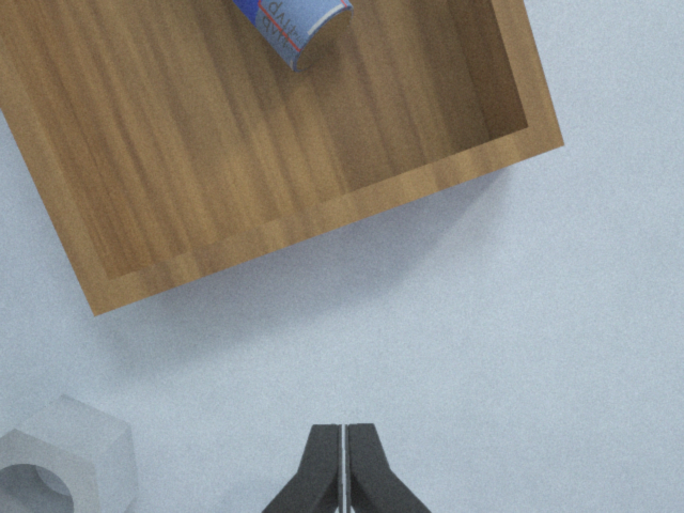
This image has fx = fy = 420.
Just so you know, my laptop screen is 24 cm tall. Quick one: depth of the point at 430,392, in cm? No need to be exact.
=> 13
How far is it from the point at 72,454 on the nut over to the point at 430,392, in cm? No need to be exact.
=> 10
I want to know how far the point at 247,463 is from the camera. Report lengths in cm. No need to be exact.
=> 13
